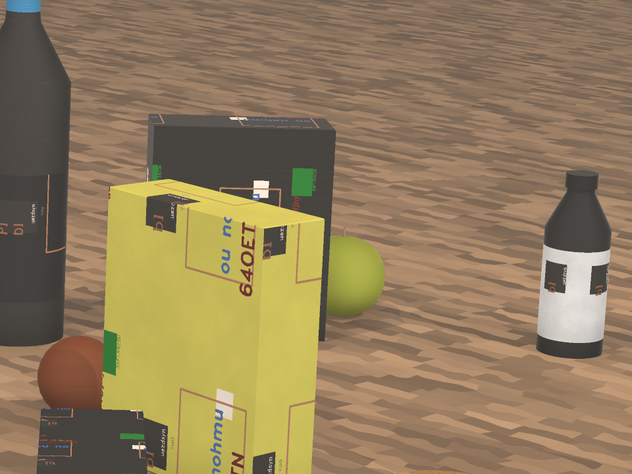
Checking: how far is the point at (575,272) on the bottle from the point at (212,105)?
Around 1.39 m.
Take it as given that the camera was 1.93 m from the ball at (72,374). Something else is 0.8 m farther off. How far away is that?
Going by the figure you gave, it's 2.73 m.
